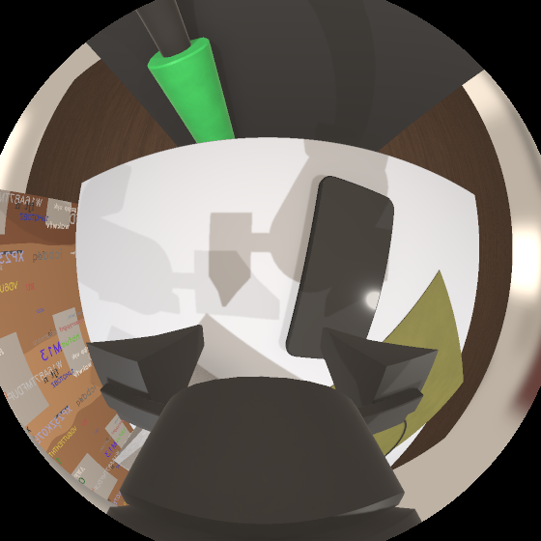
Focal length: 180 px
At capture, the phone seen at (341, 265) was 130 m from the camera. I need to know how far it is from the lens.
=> Roughly 133mm. The 130 m figure must have the wrong number or unit.
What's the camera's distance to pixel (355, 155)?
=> around 131mm
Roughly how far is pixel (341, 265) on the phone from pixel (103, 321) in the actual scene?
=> around 251mm
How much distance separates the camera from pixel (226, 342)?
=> around 145mm
